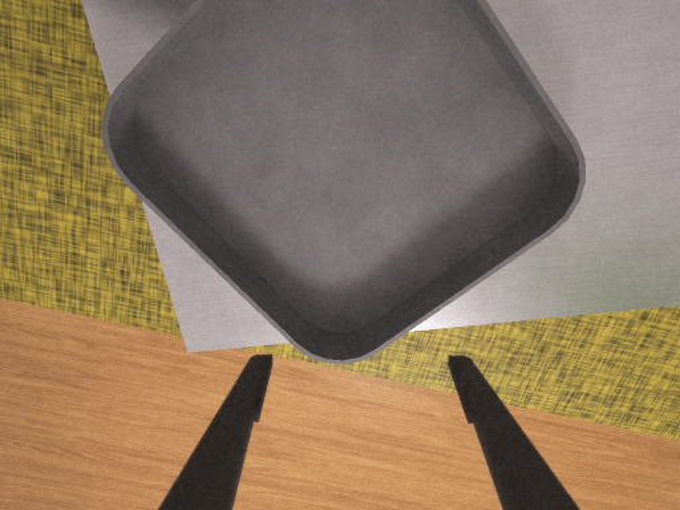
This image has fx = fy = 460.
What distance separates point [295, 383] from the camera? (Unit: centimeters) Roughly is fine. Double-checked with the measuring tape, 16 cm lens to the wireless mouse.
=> 125 cm
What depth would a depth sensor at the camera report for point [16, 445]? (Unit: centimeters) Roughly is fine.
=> 137 cm
